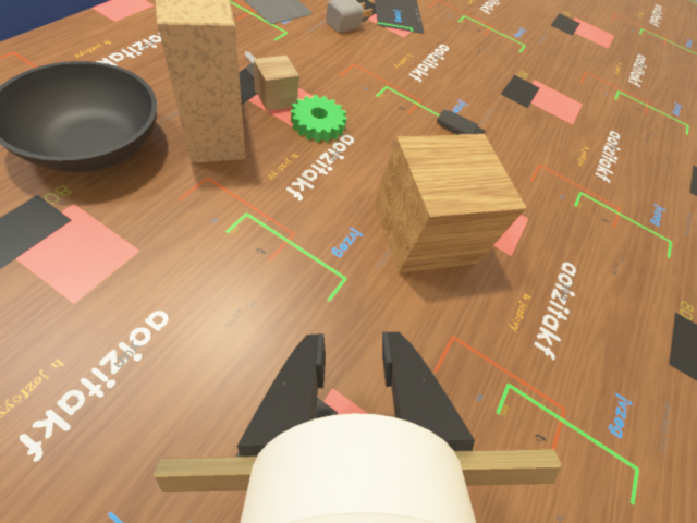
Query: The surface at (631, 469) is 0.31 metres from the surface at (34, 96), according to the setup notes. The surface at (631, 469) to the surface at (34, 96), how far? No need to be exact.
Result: 0.31 metres
